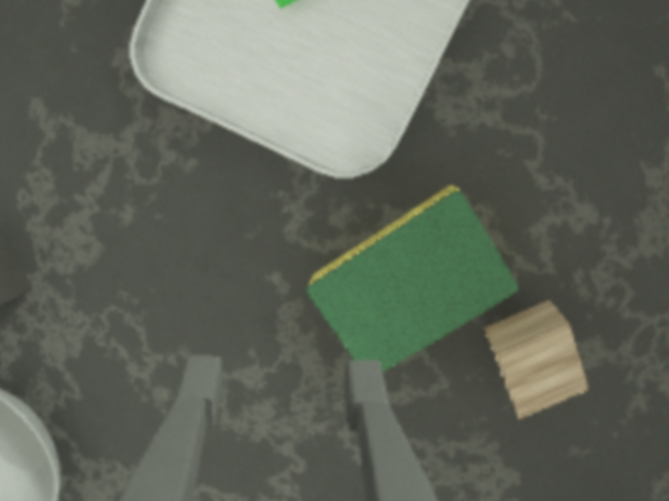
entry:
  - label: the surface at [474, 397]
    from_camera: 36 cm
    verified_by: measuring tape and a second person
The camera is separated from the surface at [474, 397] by 36 cm.
